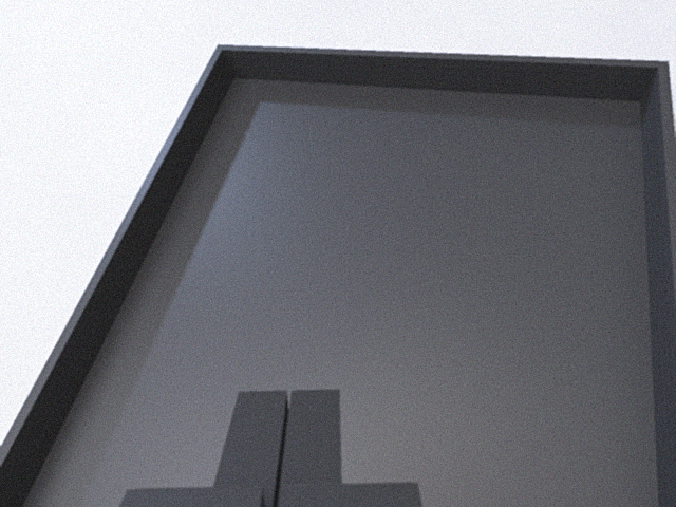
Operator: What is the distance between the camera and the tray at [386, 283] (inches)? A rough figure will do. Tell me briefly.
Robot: Looks like 6 in.
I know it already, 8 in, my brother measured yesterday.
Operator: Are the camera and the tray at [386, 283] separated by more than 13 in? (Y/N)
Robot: N
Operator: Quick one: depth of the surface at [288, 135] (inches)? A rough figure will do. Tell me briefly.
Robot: That's 10 in.
